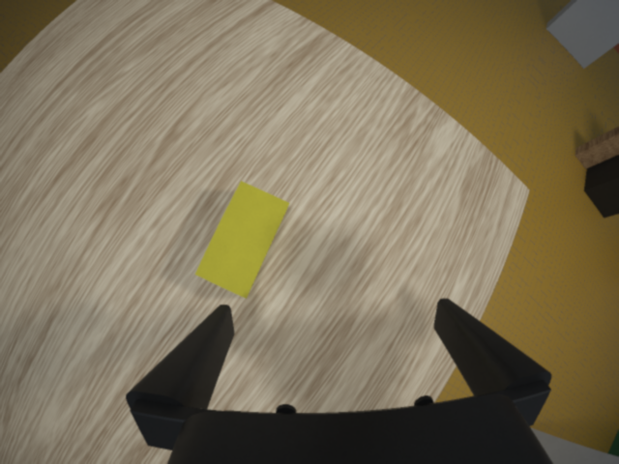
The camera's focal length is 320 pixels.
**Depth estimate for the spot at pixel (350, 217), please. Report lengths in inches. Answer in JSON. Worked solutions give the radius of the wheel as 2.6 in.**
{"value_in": 9}

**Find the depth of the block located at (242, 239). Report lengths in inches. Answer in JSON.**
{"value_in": 7.5}

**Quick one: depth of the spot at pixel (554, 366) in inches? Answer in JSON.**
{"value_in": 46.1}

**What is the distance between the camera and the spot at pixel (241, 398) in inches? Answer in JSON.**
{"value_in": 7.5}

